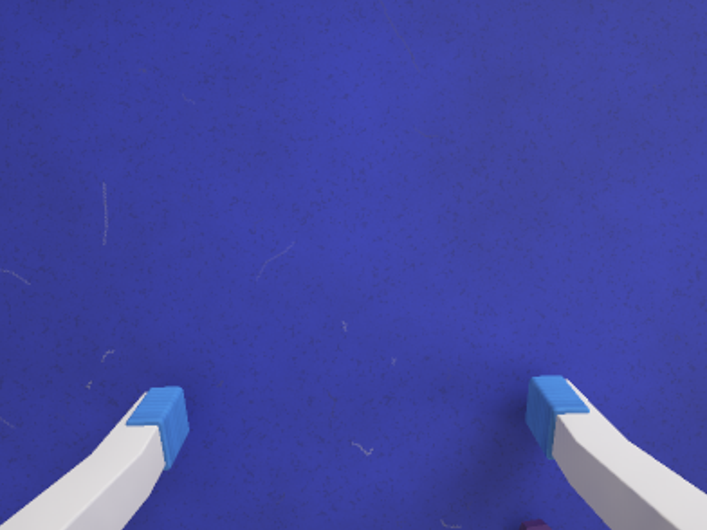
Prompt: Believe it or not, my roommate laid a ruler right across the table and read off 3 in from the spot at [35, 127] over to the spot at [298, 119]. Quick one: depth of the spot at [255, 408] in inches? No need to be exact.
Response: About 6 in

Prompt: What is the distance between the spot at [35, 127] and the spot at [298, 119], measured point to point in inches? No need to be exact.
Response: 3 in

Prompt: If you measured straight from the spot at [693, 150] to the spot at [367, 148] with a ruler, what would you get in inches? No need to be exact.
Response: About 4 in

